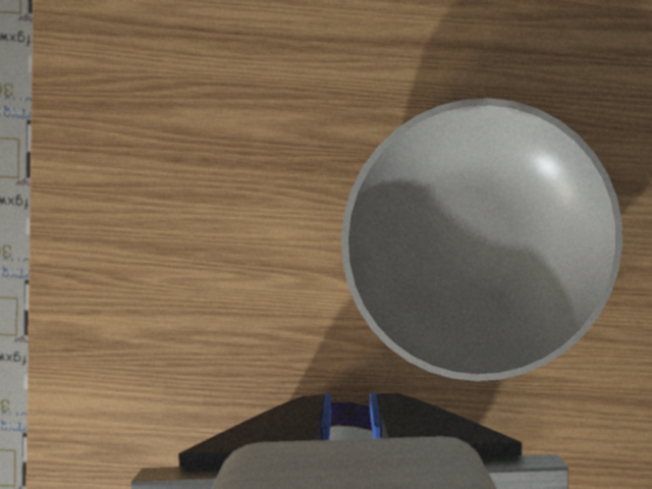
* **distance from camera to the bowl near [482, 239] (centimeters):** 21.2
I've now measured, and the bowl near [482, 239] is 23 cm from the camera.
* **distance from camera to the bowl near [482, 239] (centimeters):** 23
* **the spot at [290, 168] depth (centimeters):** 23.7
